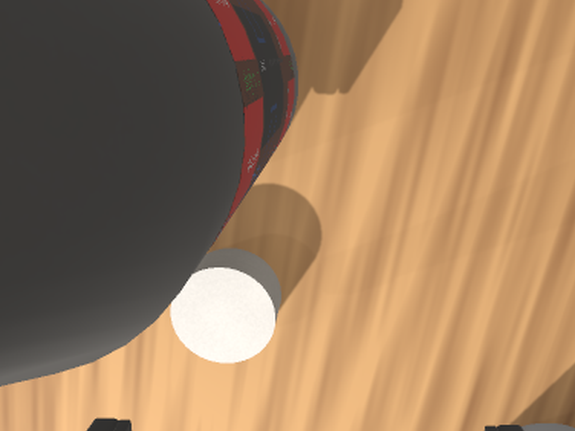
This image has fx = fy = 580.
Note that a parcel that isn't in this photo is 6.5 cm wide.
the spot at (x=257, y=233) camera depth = 16.7 cm.
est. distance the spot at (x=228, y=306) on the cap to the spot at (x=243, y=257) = 1.5 cm.
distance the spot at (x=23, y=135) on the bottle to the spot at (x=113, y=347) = 2.9 cm.
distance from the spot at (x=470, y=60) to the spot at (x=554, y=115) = 2.7 cm.
